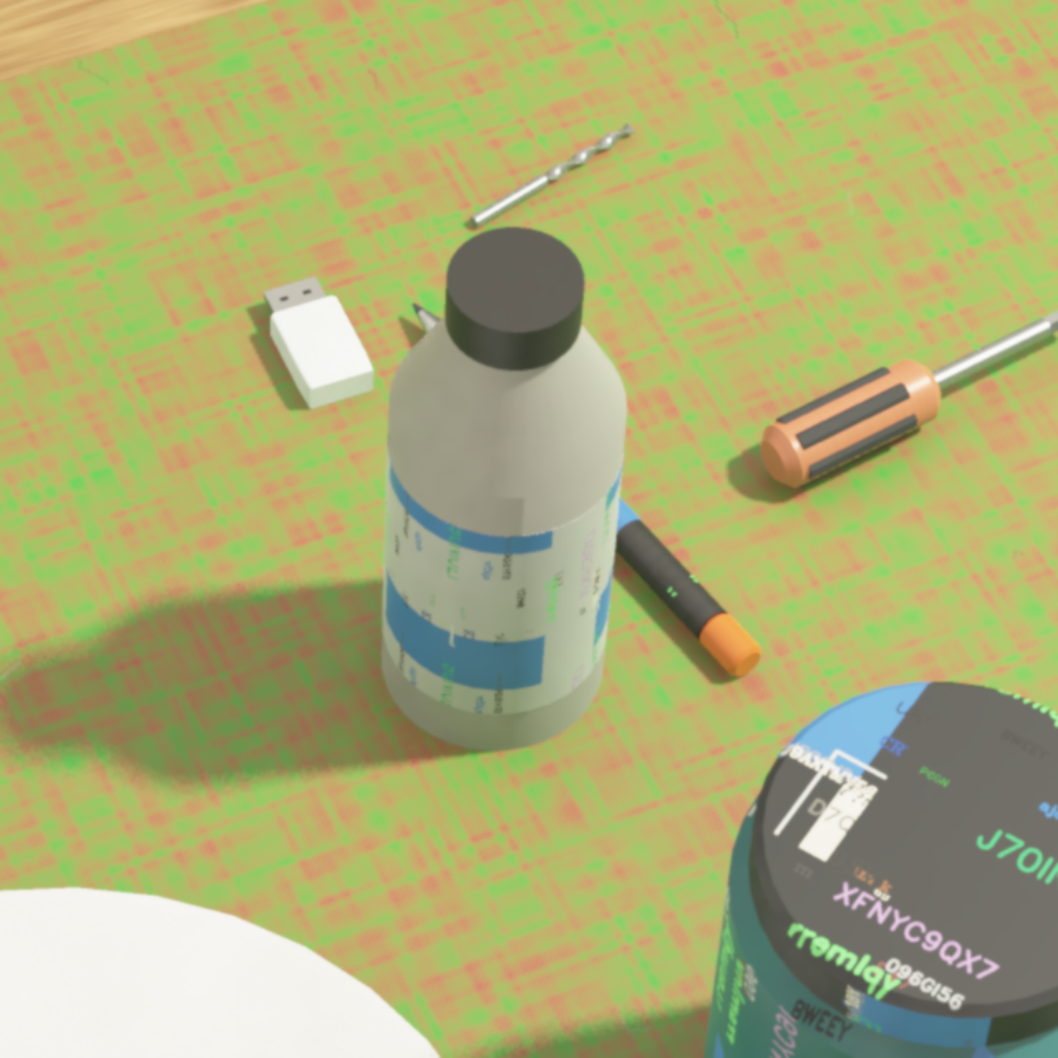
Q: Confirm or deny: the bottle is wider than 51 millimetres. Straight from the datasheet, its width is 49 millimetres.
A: no
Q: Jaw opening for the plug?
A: approx. 18 millimetres
